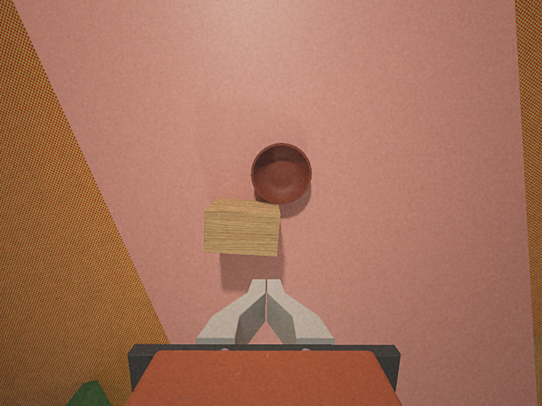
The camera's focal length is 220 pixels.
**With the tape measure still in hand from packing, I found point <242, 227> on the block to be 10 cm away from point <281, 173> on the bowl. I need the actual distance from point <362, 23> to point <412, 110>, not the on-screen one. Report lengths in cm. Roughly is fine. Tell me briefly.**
It comes to 13 cm.

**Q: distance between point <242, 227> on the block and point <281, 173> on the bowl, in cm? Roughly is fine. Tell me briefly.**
10 cm, going by the figure you gave.

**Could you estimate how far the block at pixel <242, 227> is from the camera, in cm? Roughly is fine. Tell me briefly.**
25 cm from the camera.

